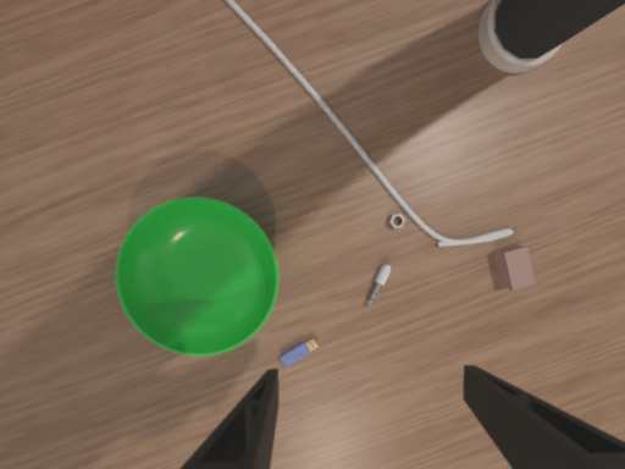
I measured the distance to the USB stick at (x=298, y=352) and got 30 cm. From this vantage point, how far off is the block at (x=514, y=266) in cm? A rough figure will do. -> 29 cm.
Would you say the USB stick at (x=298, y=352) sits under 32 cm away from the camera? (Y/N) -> Y.
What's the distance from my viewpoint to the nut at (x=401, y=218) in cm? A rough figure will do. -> 29 cm.
